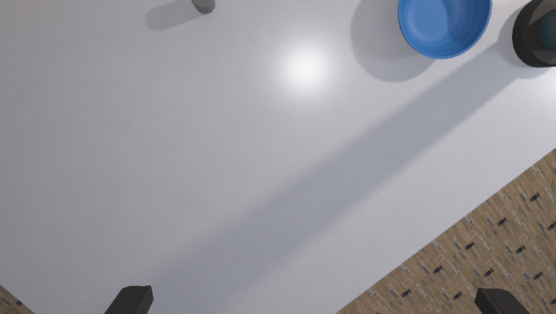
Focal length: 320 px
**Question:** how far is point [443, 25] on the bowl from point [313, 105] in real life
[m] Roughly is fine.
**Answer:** 0.19 m

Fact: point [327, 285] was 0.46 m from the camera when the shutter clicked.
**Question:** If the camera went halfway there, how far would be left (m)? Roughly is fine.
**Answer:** 0.23 m

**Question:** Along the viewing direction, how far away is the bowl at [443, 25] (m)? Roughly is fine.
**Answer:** 0.4 m

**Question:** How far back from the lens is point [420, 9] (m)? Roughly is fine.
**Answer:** 0.39 m

